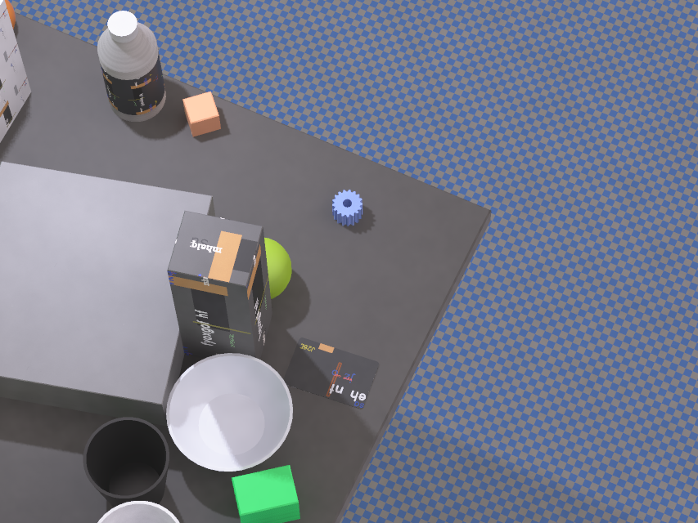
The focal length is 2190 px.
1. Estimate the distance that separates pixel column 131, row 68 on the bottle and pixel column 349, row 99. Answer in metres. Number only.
1.02
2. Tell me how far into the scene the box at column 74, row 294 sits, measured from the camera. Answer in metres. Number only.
2.19
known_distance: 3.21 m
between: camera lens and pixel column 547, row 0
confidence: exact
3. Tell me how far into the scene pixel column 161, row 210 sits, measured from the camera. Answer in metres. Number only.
2.17
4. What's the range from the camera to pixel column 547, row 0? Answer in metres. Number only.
3.21
